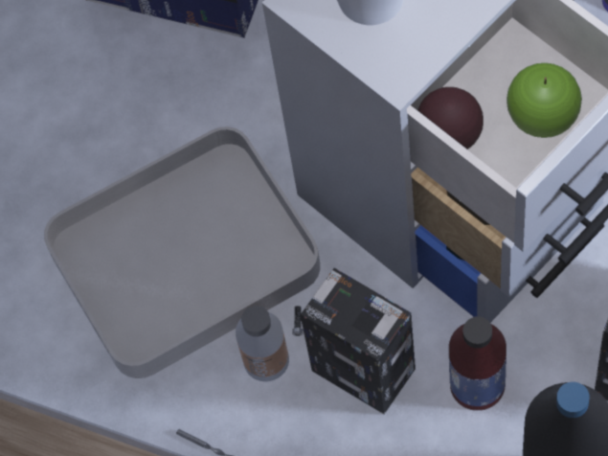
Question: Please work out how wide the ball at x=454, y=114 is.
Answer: approximately 0.06 meters

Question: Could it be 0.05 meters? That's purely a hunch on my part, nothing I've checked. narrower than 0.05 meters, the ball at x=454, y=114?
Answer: nope

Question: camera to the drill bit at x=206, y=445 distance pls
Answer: approximately 2.21 meters

